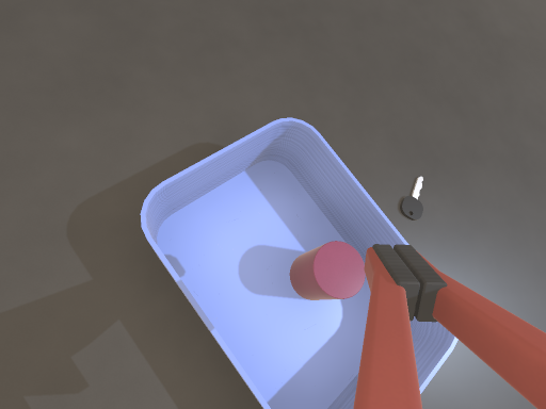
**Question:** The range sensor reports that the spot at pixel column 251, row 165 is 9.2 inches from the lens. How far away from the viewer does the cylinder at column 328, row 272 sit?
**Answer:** 7 inches from the camera.

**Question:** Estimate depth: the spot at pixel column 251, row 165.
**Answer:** 9.2 inches from the camera.

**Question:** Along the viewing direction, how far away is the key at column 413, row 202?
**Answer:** The depth is 10.5 inches.

